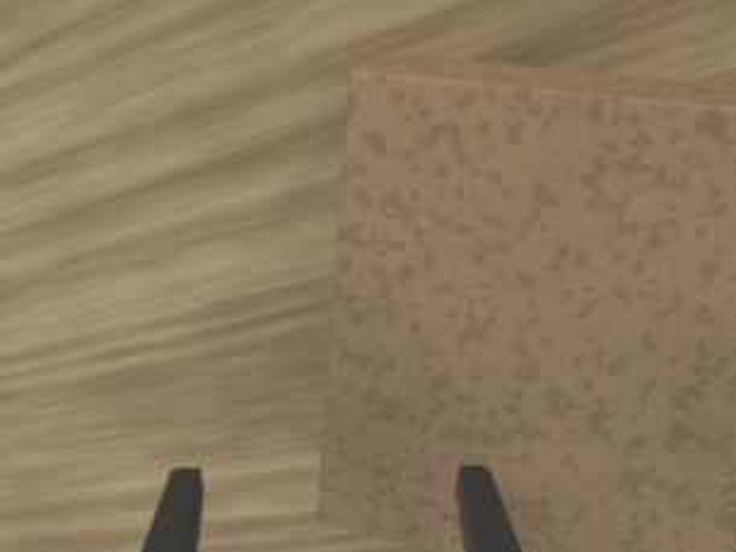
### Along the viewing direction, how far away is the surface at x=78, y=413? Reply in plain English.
It's 9.3 in away.

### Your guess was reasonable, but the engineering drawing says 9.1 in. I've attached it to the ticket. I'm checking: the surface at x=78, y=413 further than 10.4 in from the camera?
no

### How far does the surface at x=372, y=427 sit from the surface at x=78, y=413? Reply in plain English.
Straight line: 4.2 in.

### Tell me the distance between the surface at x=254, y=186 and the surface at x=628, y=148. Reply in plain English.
Straight line: 3.5 in.

